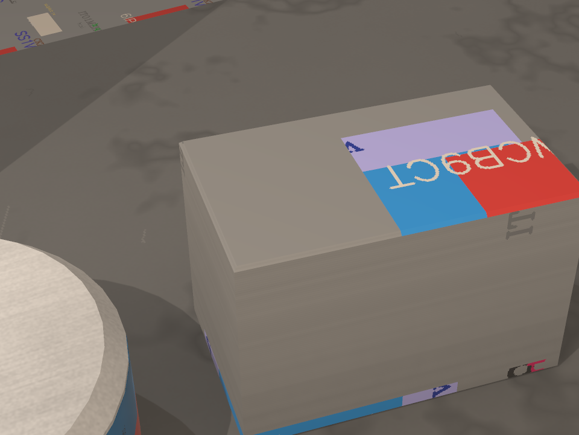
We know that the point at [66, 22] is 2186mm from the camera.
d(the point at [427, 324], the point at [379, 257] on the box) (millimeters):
26
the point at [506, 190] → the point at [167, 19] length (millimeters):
214
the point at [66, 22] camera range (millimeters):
2186
